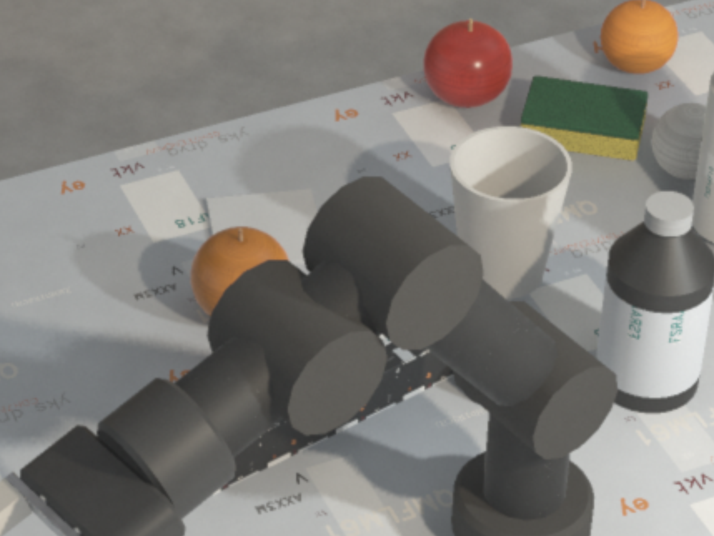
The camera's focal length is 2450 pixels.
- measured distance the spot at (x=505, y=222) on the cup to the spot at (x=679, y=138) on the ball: 20 centimetres
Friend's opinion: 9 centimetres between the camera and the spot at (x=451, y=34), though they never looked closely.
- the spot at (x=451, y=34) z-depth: 188 centimetres
